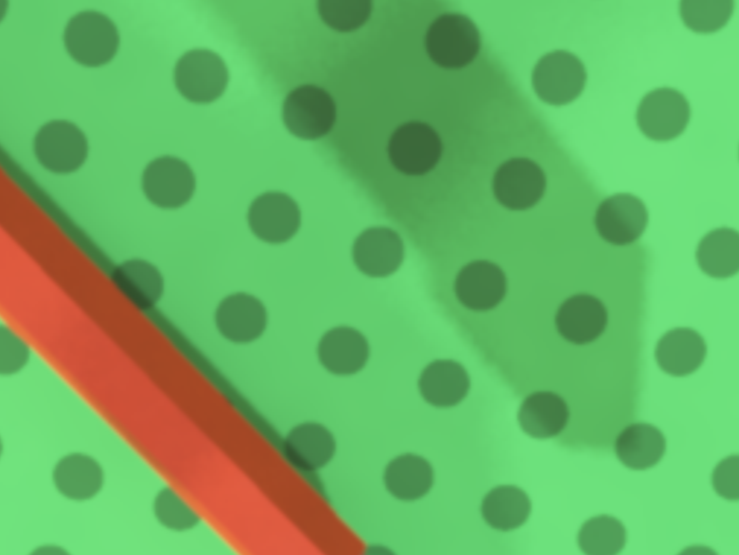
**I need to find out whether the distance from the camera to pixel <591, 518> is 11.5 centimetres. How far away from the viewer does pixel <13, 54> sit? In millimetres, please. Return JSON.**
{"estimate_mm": 127}

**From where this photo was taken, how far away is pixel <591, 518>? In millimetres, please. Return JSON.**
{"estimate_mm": 140}

